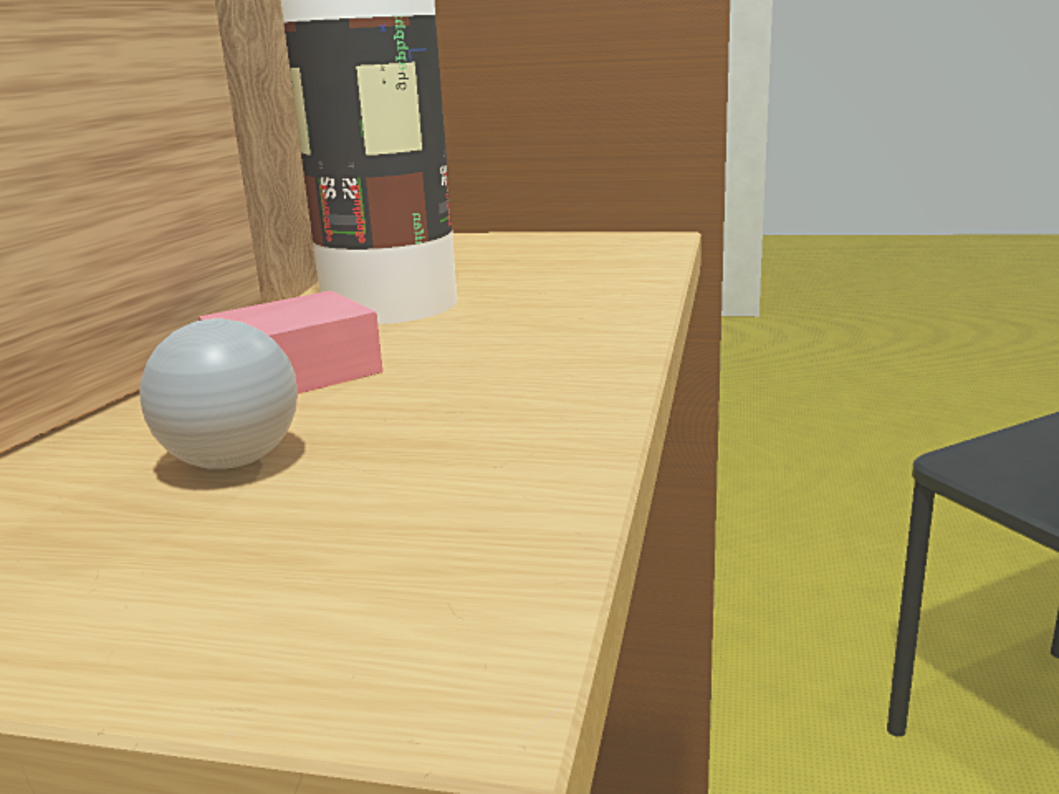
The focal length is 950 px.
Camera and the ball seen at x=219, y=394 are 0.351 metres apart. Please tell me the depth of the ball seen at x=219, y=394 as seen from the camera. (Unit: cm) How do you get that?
Distance = 35.1 cm (as stated)
There's nothing to calculate: the depth is 35.1 cm.
